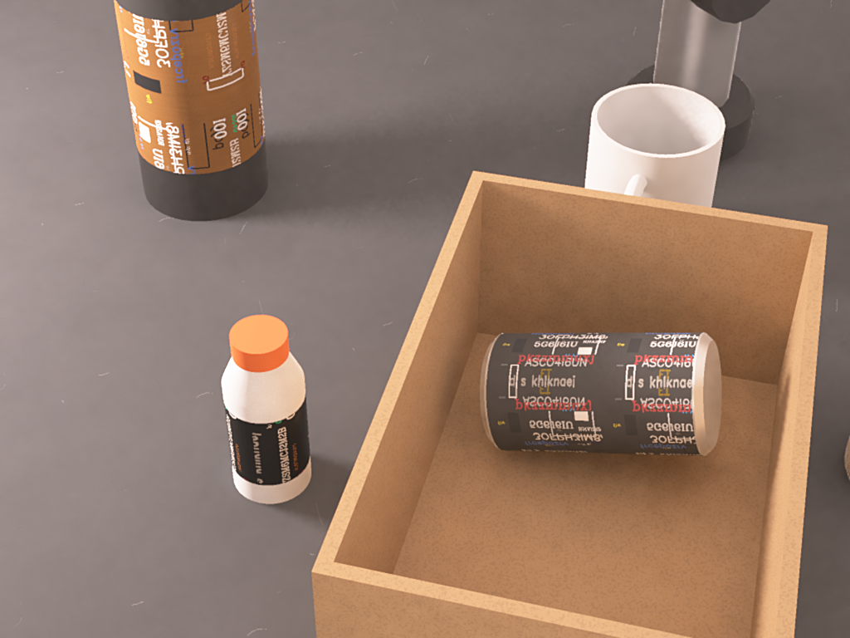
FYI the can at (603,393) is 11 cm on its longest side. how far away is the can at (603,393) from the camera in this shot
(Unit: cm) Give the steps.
Real span = 11.0 cm (from the question)
Endpoints: (480, 394), (721, 394)
Apparent span = 721 - 480 = 241 px
Focal length ≈ 1430 px
Distance from the camera = focal length * real span / apparent span = 1430 * 11.0 / 241 = 65.3 cm
